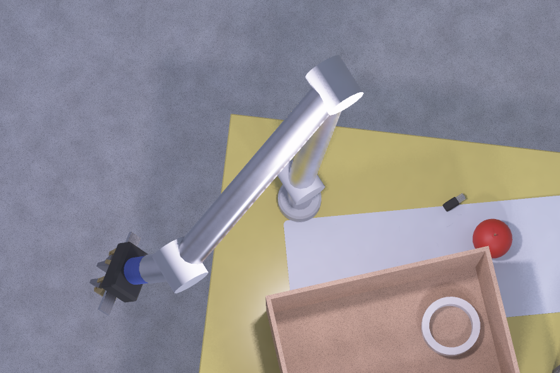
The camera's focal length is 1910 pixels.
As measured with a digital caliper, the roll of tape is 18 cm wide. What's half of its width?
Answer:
9 cm
